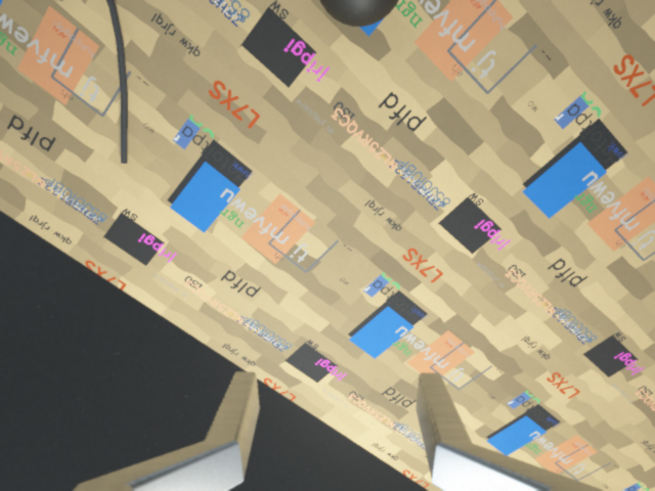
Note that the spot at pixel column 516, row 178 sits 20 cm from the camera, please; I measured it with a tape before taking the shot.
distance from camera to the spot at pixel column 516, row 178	20 cm.
